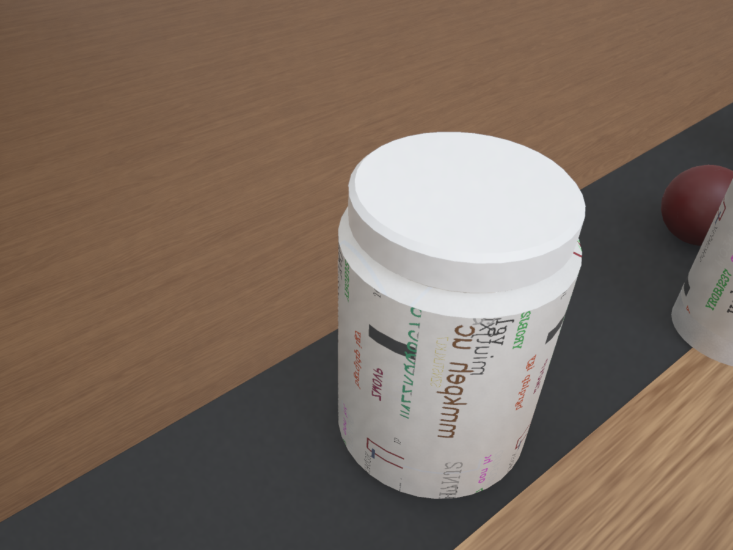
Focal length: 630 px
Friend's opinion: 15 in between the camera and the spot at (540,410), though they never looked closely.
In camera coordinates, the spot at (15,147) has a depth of 65.5 in.
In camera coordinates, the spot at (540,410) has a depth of 11.5 in.
